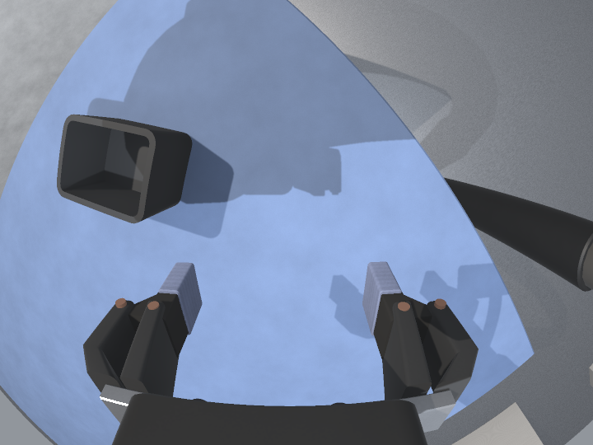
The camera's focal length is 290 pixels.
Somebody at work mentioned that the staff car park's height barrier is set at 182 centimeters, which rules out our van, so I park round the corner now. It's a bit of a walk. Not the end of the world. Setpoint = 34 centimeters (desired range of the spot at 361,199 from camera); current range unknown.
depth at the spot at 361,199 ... 25 centimeters
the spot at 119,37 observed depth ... 22 centimeters
